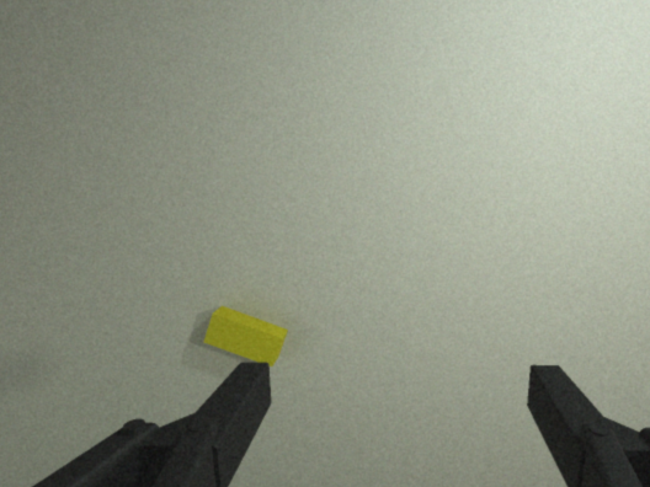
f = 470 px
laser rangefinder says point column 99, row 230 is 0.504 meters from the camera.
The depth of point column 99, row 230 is 0.504 meters.
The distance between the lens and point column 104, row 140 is 0.486 meters.
